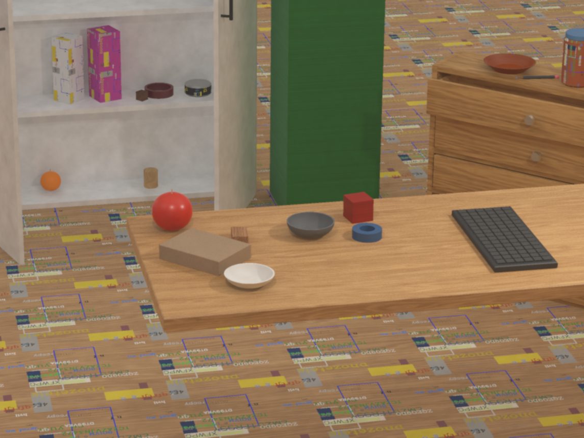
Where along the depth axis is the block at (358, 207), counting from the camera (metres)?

3.86

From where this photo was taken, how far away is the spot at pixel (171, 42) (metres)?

5.86

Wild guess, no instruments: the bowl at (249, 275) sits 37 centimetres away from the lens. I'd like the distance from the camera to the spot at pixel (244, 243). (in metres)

3.69

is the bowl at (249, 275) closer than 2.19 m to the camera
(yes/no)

no

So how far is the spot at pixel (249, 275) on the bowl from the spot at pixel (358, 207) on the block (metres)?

0.36

